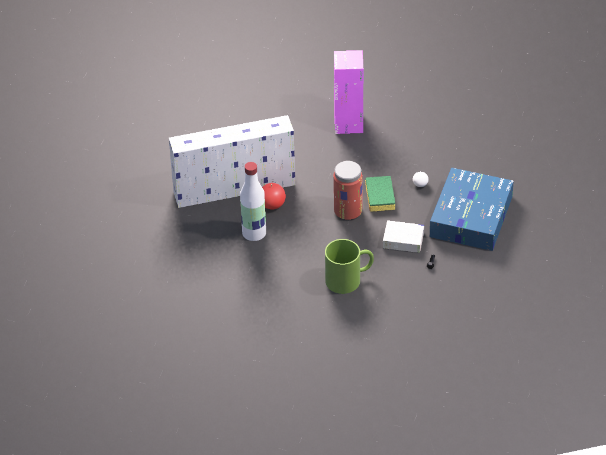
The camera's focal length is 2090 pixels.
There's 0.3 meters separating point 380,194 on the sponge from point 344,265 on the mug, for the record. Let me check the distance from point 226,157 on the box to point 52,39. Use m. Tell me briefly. Straight line: 0.73 meters.
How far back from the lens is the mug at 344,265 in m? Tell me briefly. It's 4.45 meters away.
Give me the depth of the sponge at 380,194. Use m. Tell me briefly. It's 4.69 meters away.
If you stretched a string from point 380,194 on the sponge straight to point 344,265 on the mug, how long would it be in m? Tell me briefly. I get 0.3 meters.
